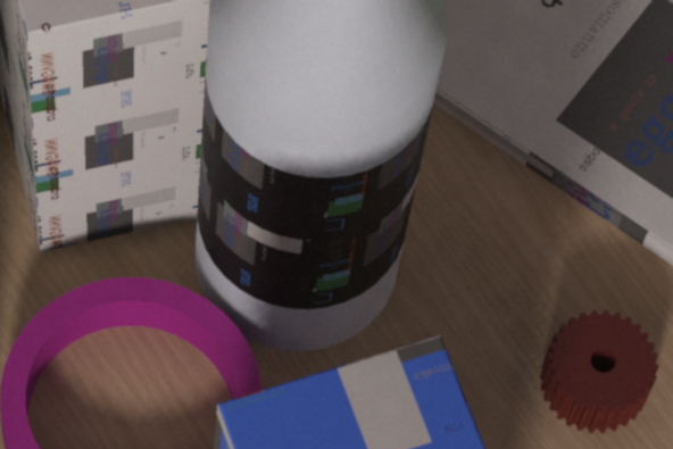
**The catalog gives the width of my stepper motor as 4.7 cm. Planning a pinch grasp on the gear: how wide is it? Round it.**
4 cm

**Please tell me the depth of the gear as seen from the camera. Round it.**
109 cm

